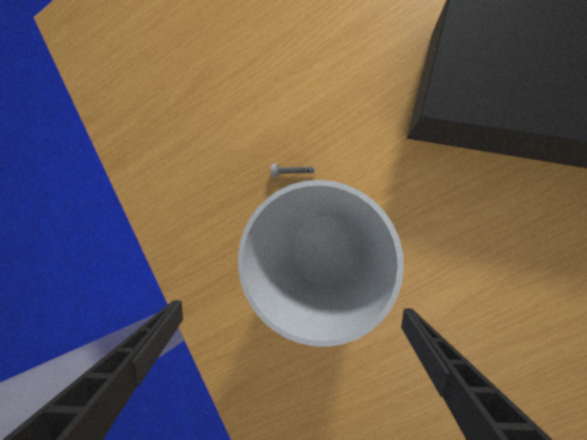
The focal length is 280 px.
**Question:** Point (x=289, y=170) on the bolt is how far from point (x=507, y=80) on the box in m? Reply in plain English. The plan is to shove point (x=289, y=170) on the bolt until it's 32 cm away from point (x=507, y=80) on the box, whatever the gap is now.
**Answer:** My estimate is 0.155 m.

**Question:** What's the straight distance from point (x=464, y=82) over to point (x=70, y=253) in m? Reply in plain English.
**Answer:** It's about 1.381 m.

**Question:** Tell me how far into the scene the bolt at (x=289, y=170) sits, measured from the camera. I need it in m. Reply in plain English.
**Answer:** Its depth is about 0.232 m.

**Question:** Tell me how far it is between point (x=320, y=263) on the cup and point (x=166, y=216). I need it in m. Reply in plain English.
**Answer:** It comes to 0.152 m.

